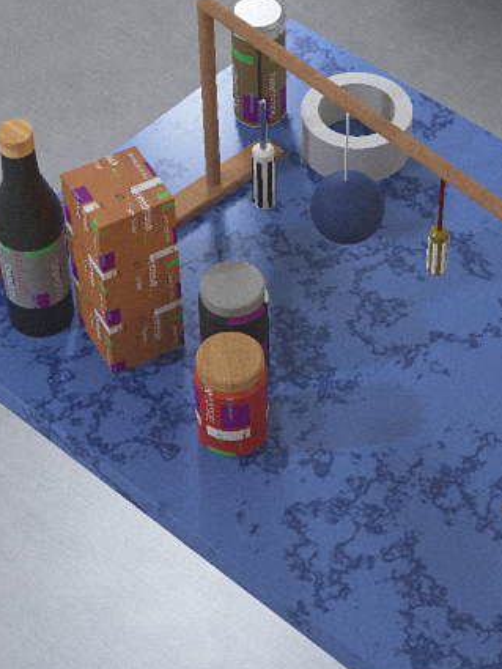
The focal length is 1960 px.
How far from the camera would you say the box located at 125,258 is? Roughly 1.66 metres.
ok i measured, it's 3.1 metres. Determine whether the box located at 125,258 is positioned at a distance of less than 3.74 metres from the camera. Yes.
